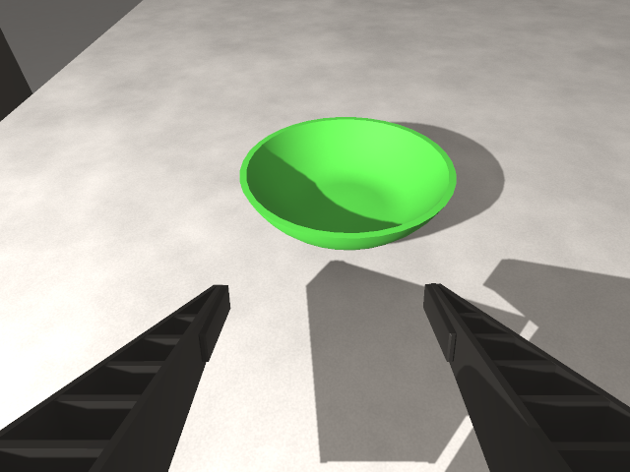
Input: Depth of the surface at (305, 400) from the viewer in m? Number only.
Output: 0.139
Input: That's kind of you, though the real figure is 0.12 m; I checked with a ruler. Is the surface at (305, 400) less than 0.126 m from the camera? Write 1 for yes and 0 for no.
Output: 1
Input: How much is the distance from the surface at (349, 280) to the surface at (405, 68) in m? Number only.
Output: 0.208
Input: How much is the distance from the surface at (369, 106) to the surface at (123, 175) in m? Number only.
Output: 0.146
